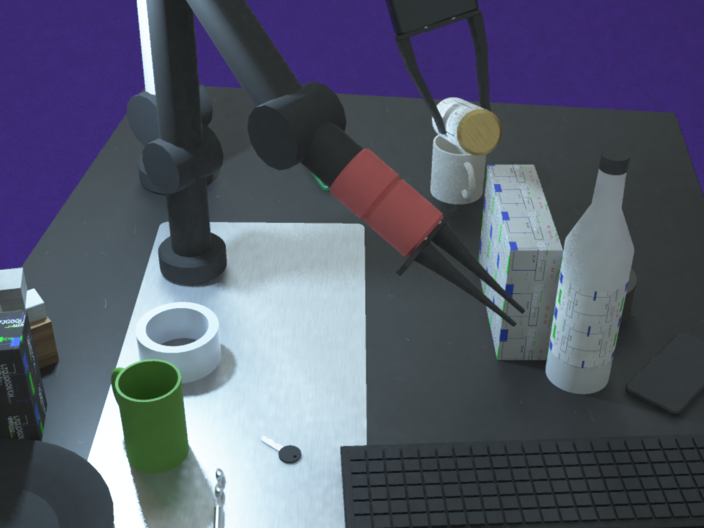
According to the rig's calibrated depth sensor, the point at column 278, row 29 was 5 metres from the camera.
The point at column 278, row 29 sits 5 metres from the camera.
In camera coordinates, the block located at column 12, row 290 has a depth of 1.41 metres.
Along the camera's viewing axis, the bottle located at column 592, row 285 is 1.34 metres out.
